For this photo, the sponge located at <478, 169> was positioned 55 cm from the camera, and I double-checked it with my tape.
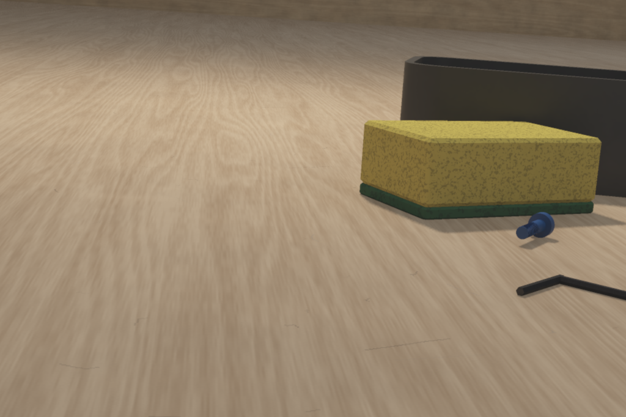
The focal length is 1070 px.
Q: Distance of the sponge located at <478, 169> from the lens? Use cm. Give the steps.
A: Distance from the camera = 55.0 cm (from the question)
So the depth is 55.0 cm.
